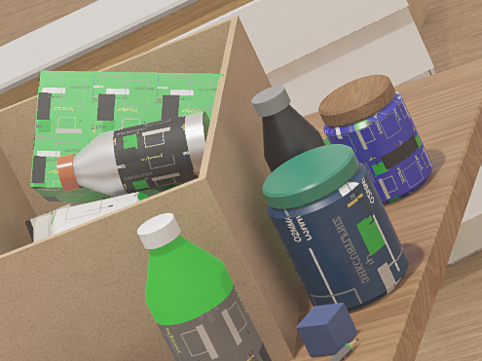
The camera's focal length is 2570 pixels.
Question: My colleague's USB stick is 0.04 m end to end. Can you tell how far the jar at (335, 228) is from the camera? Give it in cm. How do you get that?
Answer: Real size ≈ 13.4 cm
Edge pixels: (300, 155), (370, 302)
Apparent size = √((370 - 300)² + (302 - 155)²) = 163 px
Depth = focal length × real size / apparent size = 2570 × 13.4 / 163 = 211.3 cm
